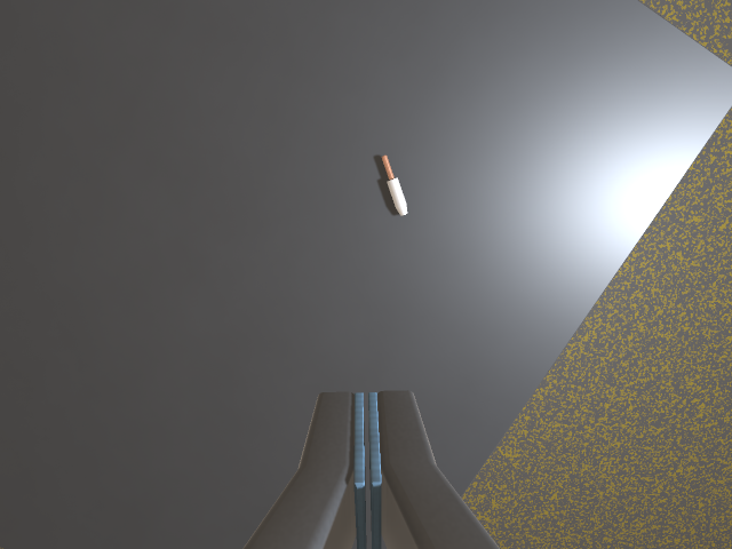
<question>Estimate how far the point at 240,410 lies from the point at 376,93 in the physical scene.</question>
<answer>~27 centimetres.</answer>
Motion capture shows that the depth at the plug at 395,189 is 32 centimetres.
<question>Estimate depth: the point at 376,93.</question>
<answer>~31.4 centimetres.</answer>
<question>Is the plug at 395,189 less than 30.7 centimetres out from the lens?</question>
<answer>No.</answer>
